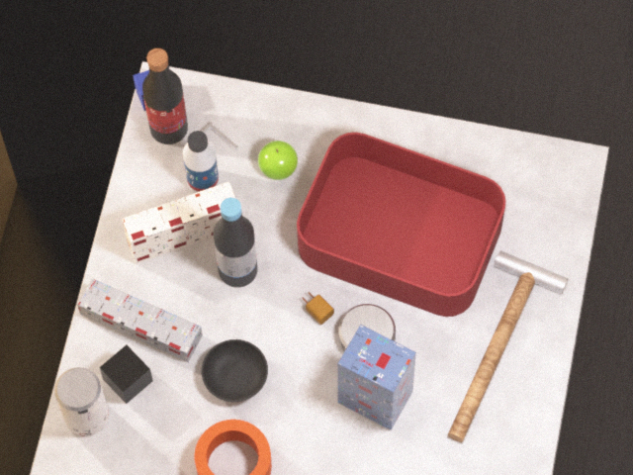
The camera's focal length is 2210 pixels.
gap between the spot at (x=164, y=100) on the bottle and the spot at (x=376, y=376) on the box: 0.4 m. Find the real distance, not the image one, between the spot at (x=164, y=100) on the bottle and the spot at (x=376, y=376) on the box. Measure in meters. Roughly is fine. 0.4 m
